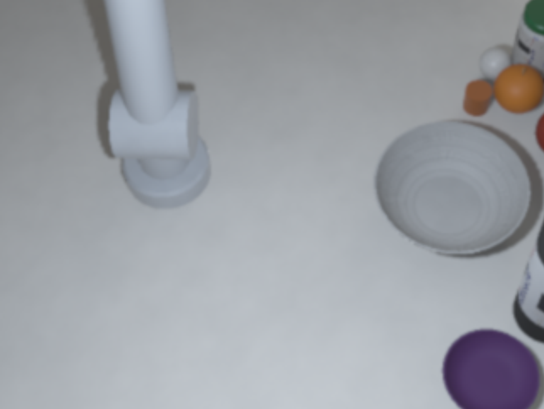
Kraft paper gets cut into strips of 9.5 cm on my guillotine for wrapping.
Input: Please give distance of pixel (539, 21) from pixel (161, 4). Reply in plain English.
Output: Somewhere around 47.3 cm.
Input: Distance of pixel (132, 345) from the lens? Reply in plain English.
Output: 104.1 cm from the camera.
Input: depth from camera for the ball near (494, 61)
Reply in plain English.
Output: Depth: 116.7 cm.
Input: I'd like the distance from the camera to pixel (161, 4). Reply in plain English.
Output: The depth is 93.5 cm.
